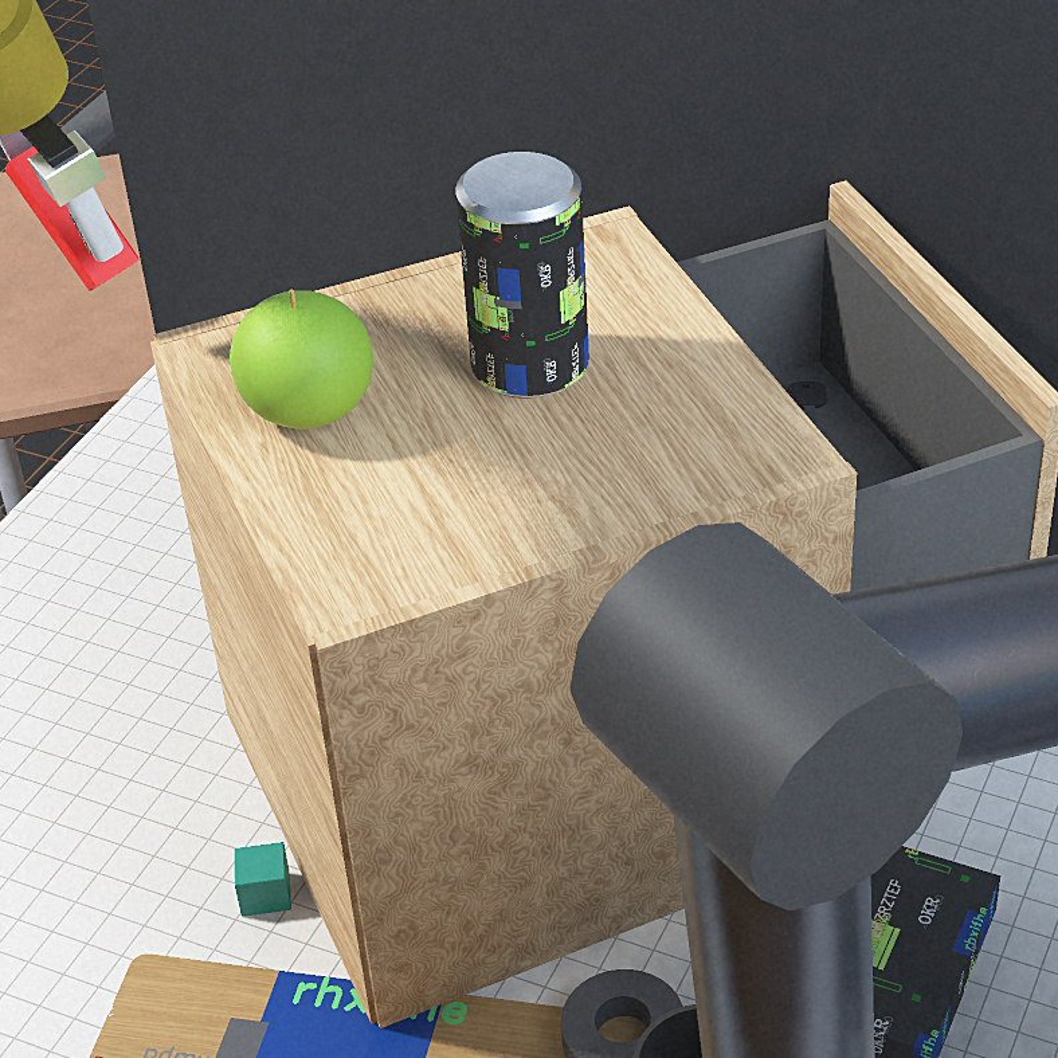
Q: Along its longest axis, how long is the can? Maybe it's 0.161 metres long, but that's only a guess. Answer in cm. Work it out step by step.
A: Depth ≈ 119.2 cm
Edges: (515, 152), (534, 398)
Size in pixels = √((534 − 515)² + (398 − 152)²) = 247 px
Focal length ≈ 2210 px
Real size = depth × size in pixels ÷ focal length = 119.2 × 247 ÷ 2210 = 13.3 cm
